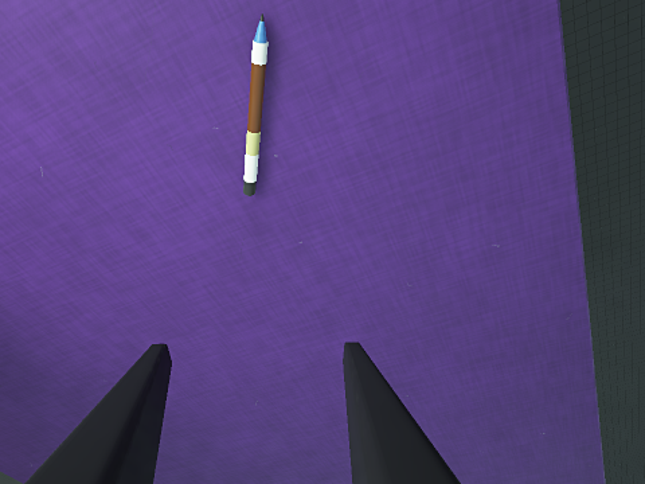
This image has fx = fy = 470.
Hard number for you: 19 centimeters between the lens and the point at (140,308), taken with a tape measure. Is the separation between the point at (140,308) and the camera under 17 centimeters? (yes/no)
no

